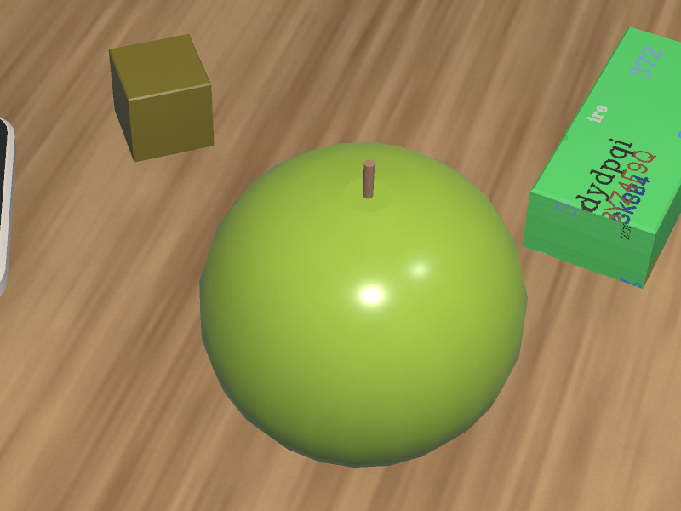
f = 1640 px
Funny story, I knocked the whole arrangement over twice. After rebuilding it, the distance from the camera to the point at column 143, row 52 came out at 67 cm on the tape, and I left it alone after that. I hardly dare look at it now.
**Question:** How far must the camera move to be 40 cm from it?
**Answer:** Going by the figure you gave, it's 27 cm.

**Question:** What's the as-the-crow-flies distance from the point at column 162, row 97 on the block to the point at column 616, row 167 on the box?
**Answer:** As the crow flies, the point at column 162, row 97 on the block to the point at column 616, row 167 on the box is 18 cm.

